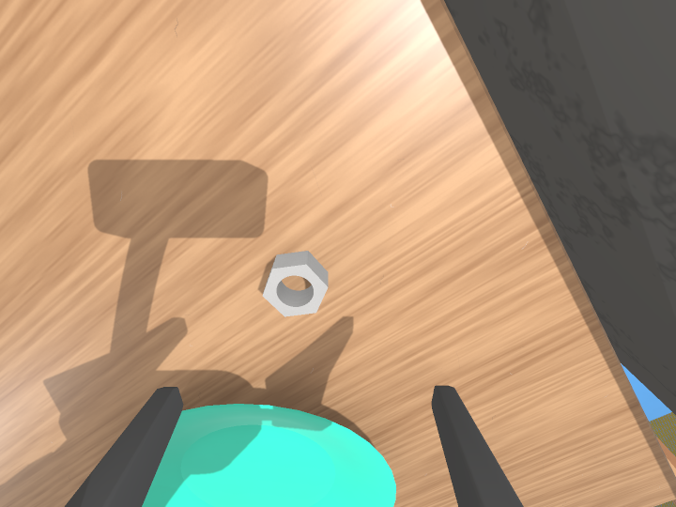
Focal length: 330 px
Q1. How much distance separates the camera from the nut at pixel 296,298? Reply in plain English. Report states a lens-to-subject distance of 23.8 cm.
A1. I'll go with the given 23.8 cm.

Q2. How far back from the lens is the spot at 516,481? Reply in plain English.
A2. It's 36.5 cm away.

